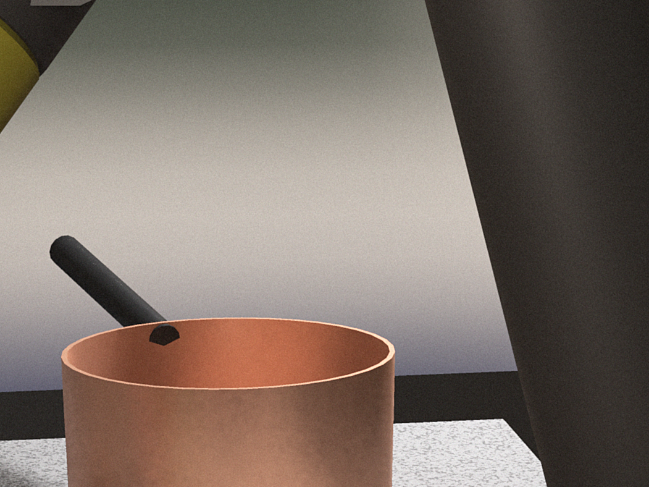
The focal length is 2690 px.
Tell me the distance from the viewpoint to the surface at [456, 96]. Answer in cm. 87 centimetres
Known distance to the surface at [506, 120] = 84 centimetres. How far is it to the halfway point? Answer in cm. 42 centimetres
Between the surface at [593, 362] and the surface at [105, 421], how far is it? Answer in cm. 71 centimetres
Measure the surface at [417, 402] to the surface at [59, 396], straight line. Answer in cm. 75 centimetres
